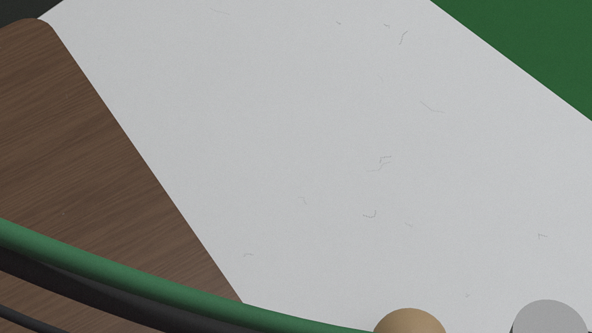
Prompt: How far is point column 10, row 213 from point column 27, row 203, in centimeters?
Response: About 1.1cm

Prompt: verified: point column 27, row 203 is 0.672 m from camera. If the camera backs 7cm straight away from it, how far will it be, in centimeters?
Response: 74.2cm

